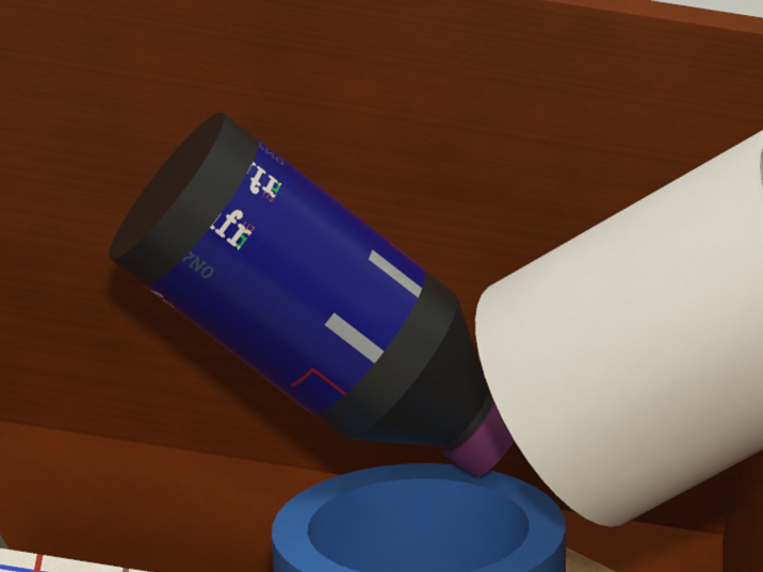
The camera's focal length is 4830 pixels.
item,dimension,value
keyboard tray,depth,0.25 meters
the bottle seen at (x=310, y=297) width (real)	0.06 meters
